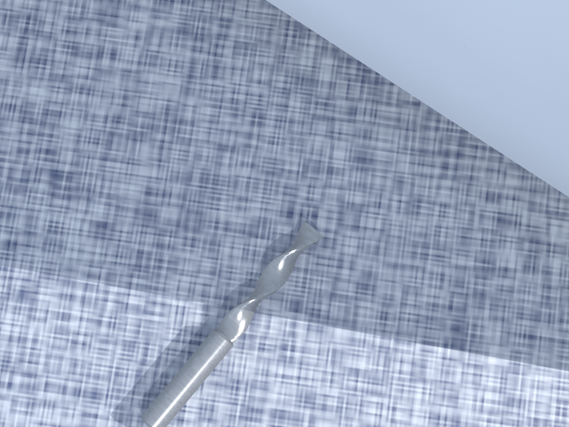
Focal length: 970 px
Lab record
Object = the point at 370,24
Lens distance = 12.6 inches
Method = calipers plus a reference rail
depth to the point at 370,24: 12.6 inches
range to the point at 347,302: 13.6 inches
